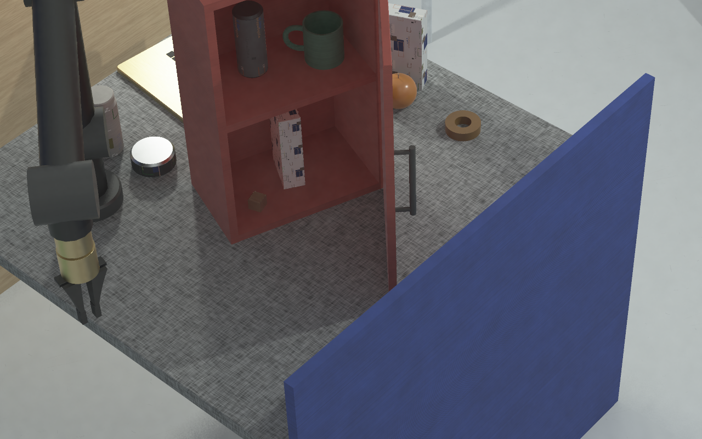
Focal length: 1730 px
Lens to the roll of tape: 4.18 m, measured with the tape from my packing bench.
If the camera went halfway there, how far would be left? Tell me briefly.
That comes to 2.09 m.
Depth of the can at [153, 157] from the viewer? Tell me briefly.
4.12 m from the camera.
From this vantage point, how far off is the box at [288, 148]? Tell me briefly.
Depth: 3.98 m.
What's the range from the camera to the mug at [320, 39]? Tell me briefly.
That's 3.79 m.
